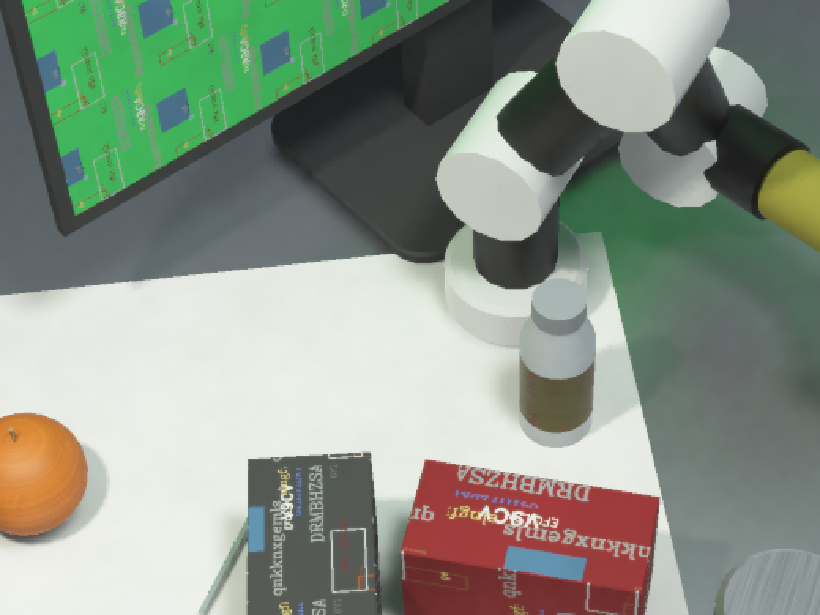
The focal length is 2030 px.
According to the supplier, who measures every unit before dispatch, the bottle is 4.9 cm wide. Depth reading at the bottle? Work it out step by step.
Real size ~ 4.9 cm, as given
Edge pixels: (519, 362), (595, 362)
Size in pixels = 595 - 519 = 76 px
Depth = focal length * real size / size in pixels = 2030 * 4.9 / 76 = 130.9 cm
